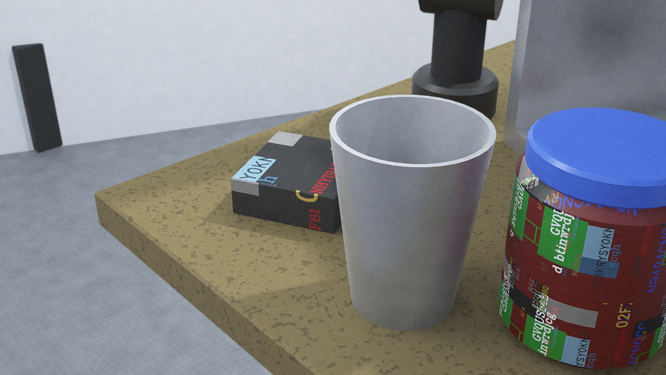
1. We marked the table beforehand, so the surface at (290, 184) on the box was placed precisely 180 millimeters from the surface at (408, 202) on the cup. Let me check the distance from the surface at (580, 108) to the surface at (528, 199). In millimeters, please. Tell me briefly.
It comes to 81 millimeters.
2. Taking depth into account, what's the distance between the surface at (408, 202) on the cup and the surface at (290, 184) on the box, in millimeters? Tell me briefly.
Straight line: 180 millimeters.
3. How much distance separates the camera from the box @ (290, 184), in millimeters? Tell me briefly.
The camera is 601 millimeters from the box @ (290, 184).
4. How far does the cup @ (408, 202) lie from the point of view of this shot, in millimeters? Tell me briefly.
439 millimeters from the camera.
